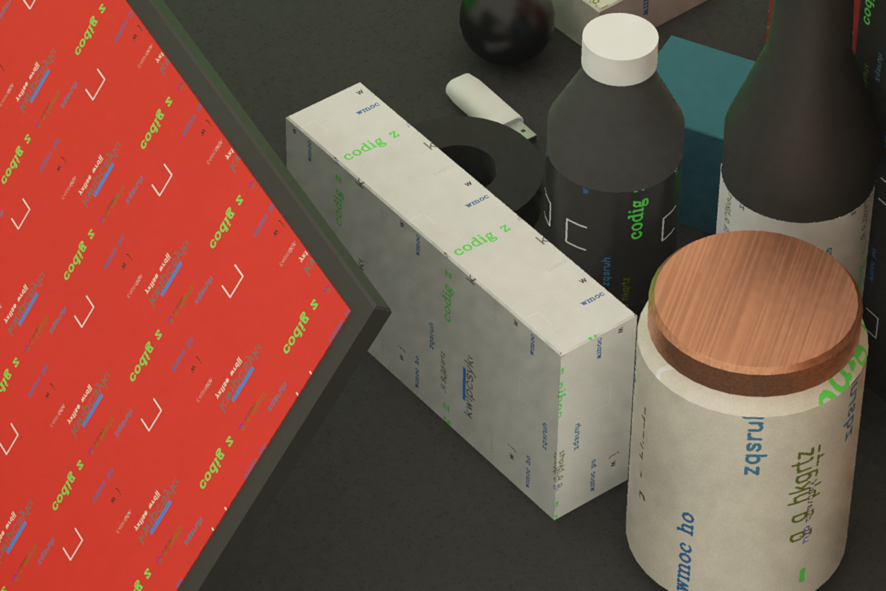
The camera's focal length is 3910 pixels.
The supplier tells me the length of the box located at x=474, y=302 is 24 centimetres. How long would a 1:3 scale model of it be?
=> 8 centimetres.
